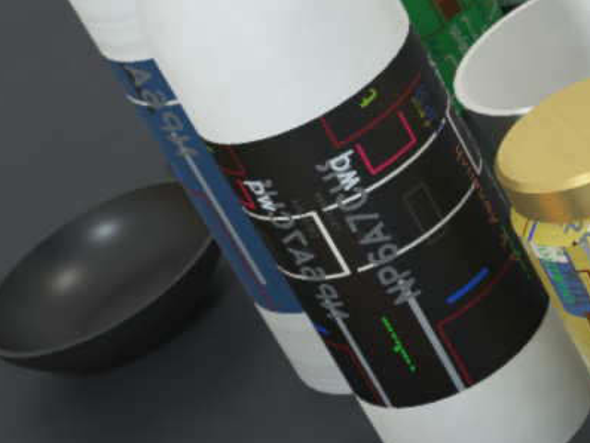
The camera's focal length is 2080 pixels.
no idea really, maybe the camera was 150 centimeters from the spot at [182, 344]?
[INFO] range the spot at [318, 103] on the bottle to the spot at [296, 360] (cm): 19
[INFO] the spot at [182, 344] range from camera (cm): 87.4
